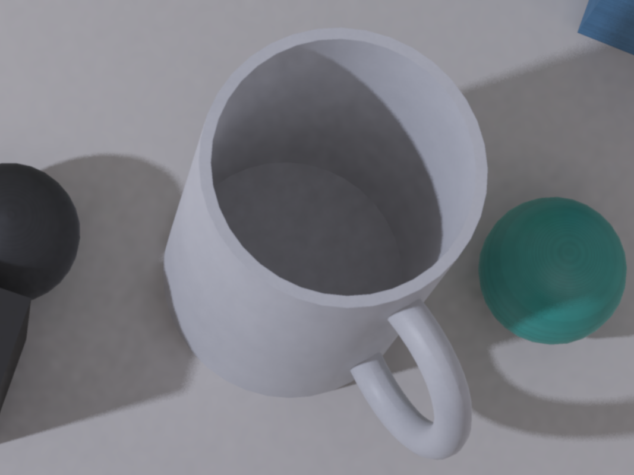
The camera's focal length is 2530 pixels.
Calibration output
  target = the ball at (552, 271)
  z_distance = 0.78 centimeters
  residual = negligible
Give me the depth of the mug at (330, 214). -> 74.5 centimeters.
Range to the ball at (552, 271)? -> That 0.78 centimeters doesn't fit this picture. I'd estimate 71 centimeters.
